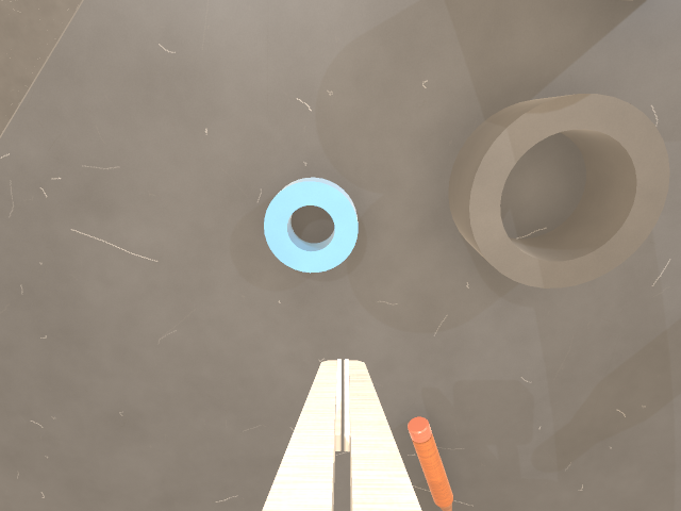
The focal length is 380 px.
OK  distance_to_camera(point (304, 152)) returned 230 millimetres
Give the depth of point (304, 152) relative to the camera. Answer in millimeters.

230

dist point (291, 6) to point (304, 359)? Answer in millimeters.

220

